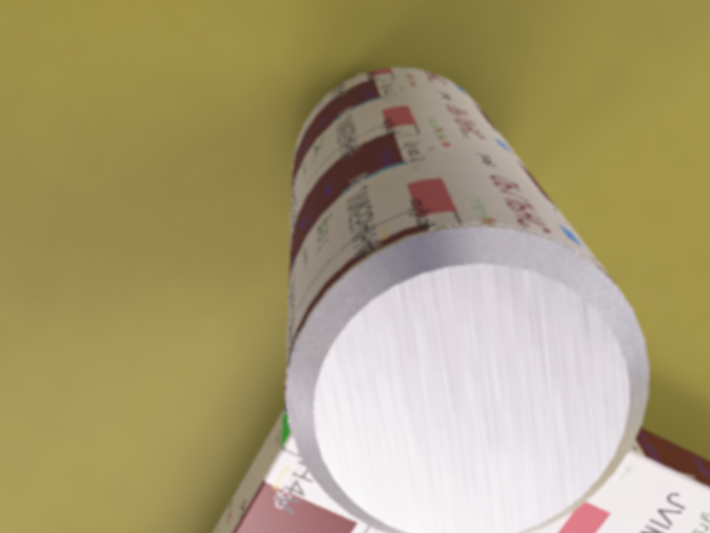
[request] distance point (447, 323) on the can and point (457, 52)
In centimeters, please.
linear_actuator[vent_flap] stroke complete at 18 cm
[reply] 13.6
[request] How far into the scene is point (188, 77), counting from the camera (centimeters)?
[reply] 26.1
